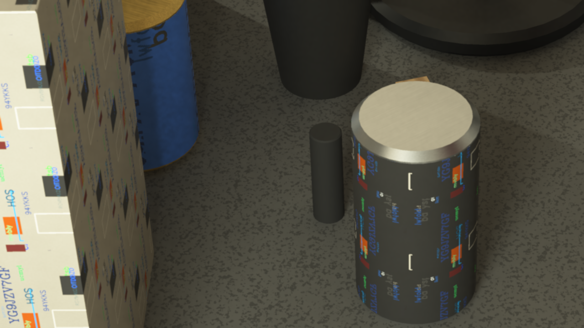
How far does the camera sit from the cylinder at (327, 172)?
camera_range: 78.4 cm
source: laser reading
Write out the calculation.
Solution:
Distance ~ 78.4 cm (given)
So the depth is 78.4 cm.
